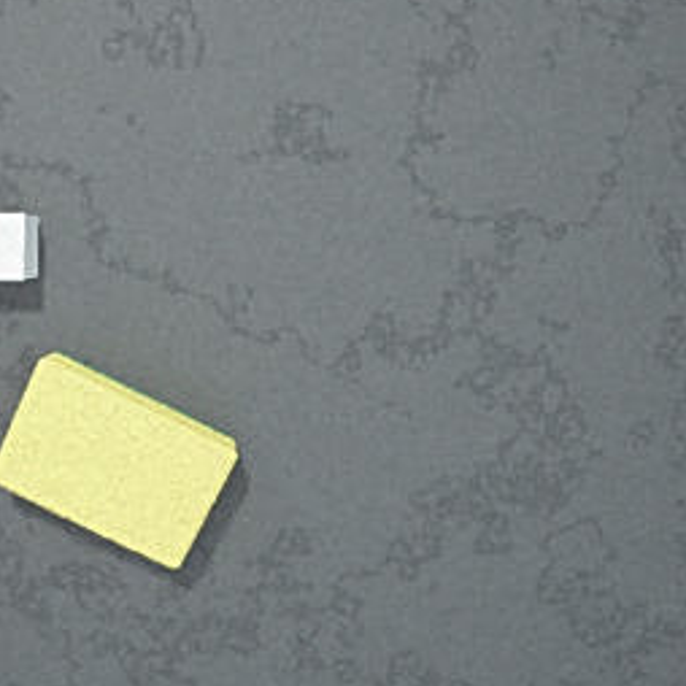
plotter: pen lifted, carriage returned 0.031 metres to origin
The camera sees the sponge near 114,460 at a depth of 0.341 metres.
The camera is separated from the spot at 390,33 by 0.367 metres.
